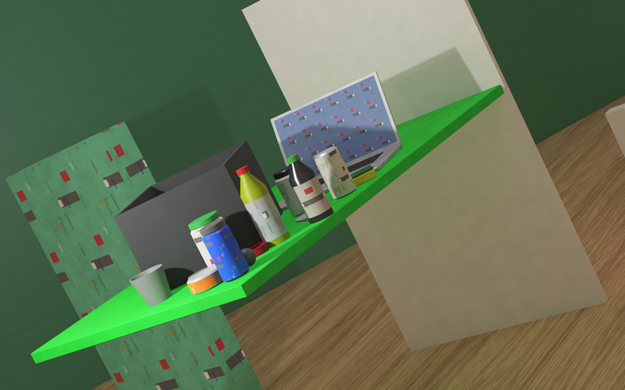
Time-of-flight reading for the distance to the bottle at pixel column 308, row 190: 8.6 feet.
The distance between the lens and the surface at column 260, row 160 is 18.7 feet.
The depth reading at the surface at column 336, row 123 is 10.4 feet.
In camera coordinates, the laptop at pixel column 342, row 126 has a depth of 10.4 feet.
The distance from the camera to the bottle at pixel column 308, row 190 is 8.6 feet.
